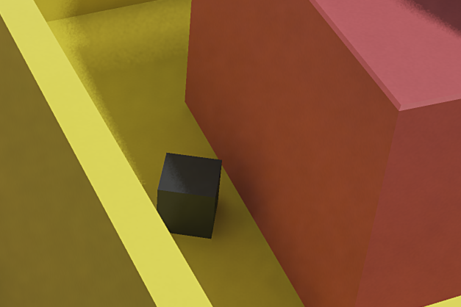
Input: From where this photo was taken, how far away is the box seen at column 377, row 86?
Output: About 23.8 centimetres.
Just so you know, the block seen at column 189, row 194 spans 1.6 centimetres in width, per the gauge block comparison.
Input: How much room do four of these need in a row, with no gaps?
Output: 6.4 centimetres.
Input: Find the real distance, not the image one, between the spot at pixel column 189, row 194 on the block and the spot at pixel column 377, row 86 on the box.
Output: About 8.1 centimetres.
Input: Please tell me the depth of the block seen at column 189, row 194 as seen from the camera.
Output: About 29.3 centimetres.
